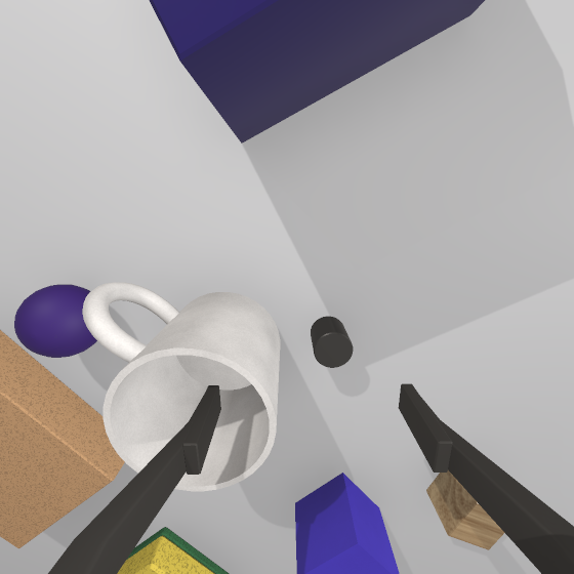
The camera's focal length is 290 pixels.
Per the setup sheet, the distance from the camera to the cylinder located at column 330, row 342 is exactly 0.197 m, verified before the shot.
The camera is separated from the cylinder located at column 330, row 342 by 0.197 m.
